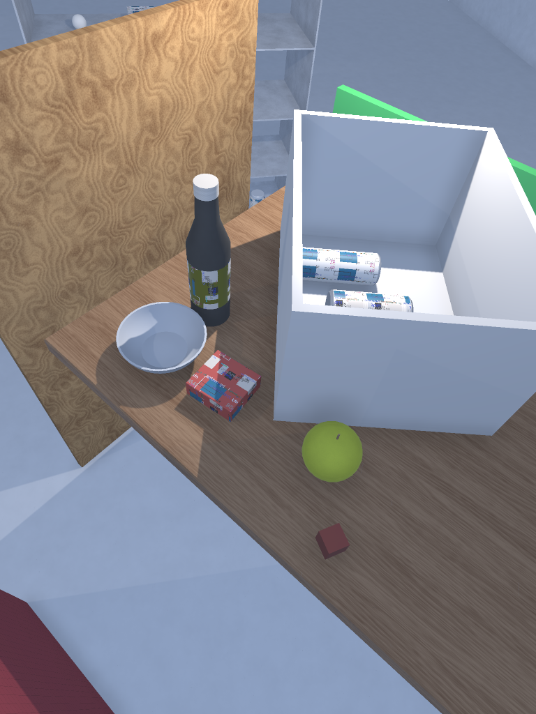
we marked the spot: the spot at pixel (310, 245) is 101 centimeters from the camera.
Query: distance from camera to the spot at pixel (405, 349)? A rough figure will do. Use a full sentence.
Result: The range from the camera to the spot at pixel (405, 349) is 59 centimeters.
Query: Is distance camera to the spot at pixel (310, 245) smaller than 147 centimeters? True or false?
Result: True
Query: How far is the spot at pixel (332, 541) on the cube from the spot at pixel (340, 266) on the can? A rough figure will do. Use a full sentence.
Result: The spot at pixel (332, 541) on the cube and the spot at pixel (340, 266) on the can are 51 centimeters apart.
